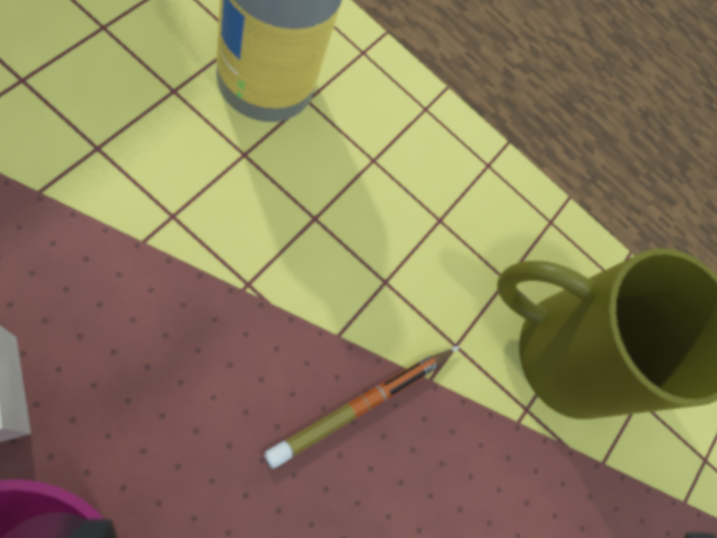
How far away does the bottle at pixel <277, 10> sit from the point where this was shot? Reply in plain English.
Measured from the camera, the bottle at pixel <277, 10> is 26.2cm away.
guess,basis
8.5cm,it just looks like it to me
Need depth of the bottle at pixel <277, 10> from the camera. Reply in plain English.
Seen from the camera, the bottle at pixel <277, 10> lies at a depth of 26.2cm.
